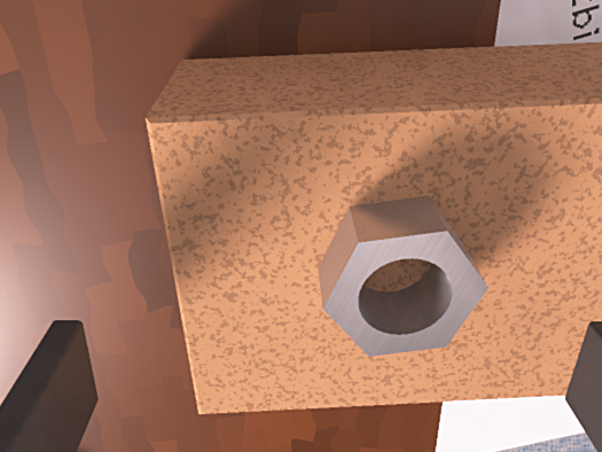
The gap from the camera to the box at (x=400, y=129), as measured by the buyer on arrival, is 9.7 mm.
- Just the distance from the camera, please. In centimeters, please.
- 9.7 mm can't be right. It looks like about 9.7 centimeters.
